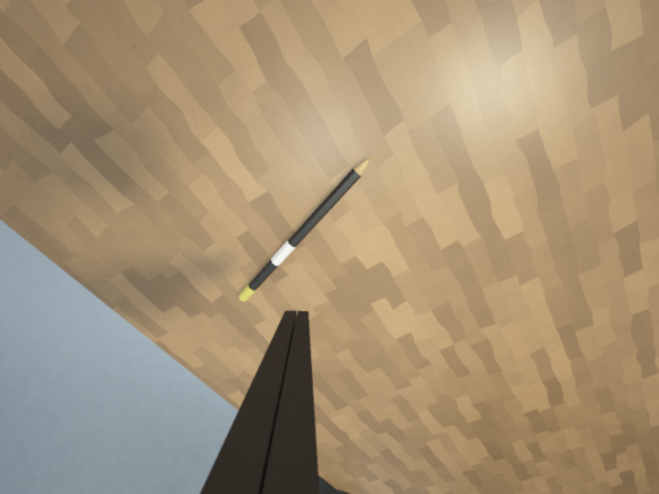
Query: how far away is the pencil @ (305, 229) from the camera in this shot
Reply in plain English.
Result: The depth of the pencil @ (305, 229) is 0.176 metres.
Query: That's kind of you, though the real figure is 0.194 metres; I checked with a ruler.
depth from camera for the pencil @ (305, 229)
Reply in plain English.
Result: Measured from the camera, the pencil @ (305, 229) is 0.194 metres away.
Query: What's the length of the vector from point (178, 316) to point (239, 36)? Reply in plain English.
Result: The segment joining point (178, 316) and point (239, 36) has a length of 0.221 metres.
